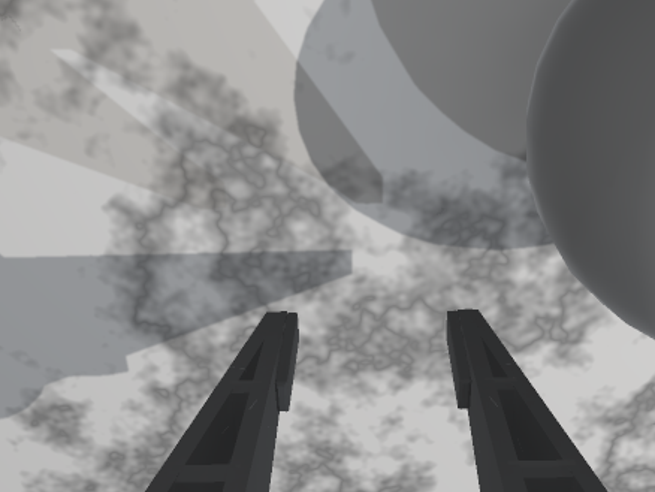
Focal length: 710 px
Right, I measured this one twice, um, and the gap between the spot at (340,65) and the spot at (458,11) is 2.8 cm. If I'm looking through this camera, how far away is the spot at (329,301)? 18.5 cm.
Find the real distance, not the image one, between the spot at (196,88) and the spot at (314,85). 2.6 cm.
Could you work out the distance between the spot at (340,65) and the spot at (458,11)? 2.8 cm.
